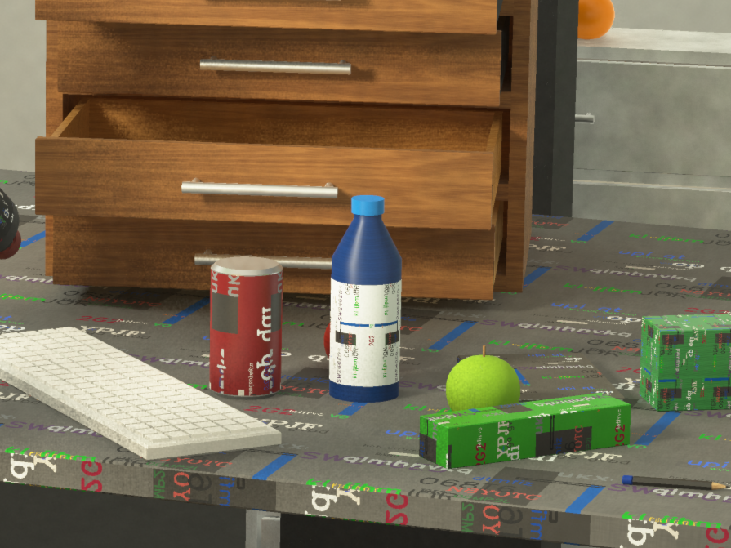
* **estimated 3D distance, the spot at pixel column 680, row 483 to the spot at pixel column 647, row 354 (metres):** 0.31
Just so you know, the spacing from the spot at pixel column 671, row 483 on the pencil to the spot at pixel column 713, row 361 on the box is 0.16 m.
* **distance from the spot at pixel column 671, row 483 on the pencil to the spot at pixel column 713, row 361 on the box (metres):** 0.16
